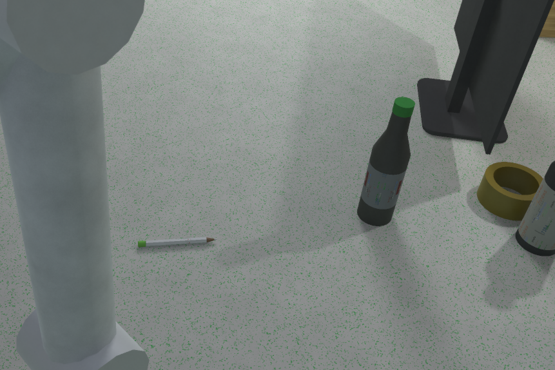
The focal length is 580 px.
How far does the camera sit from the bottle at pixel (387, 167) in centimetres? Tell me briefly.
About 91.3 cm.
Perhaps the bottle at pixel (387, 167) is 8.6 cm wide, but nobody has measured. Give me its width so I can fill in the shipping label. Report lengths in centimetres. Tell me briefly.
The bottle at pixel (387, 167): about 5.8 cm.
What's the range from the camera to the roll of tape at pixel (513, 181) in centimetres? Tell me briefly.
Roughly 106.8 cm from the viewpoint.
